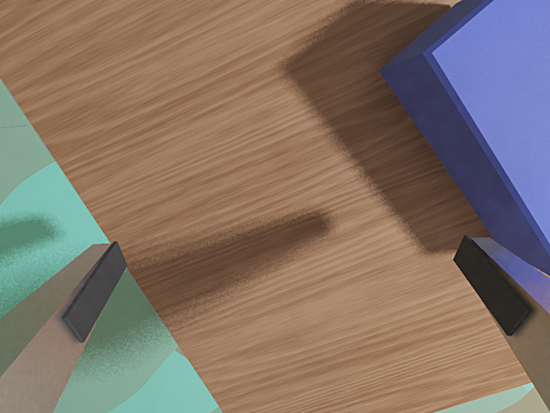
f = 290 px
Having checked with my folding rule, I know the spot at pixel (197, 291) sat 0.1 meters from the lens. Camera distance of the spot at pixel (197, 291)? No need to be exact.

0.1 meters

